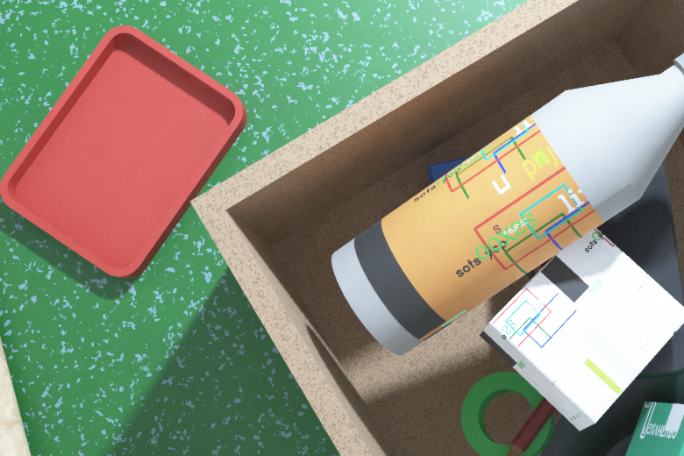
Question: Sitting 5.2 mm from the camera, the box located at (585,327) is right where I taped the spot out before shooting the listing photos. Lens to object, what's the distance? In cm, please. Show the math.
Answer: 5.2 mm can't be right, so I'll go by the picture.
Physical size ~ 8.3 cm
Edges: (531, 384), (640, 269)
Apparent size = sqrt((640 - 531)**2 + (384 - 269)**2) = 158 px
Focal length ~ 950 px
Distance = focal length * physical size / apparent size = 950 * 8.3 / 158 = 49.9 cm
